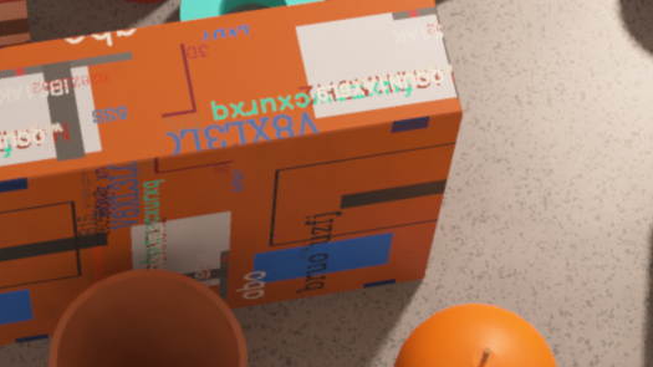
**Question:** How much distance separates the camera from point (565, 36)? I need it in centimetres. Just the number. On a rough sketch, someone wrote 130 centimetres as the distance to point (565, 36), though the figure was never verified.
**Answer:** 106.7

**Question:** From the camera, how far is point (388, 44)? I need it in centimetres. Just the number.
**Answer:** 87.9

